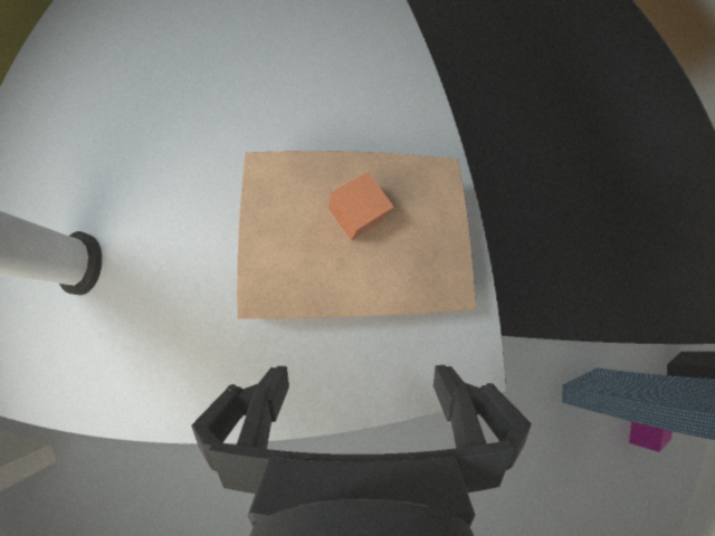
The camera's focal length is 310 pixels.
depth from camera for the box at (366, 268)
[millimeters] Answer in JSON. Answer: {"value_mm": 281}
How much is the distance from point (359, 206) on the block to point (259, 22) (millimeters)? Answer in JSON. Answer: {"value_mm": 464}
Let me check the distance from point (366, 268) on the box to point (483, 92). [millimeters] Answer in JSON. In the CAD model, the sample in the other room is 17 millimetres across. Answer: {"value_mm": 822}
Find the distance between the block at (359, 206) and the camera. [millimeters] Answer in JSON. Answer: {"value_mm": 249}
